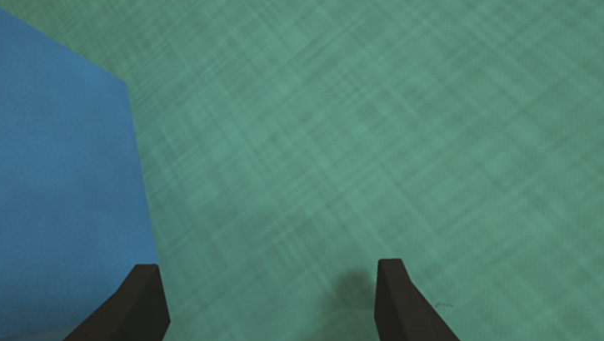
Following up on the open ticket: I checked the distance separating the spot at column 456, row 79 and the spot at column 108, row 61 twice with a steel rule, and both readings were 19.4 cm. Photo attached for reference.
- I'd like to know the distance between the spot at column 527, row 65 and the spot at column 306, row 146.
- 9.3 cm
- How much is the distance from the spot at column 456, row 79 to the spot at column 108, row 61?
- 19.4 cm
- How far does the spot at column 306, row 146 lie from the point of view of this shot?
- 15.7 cm
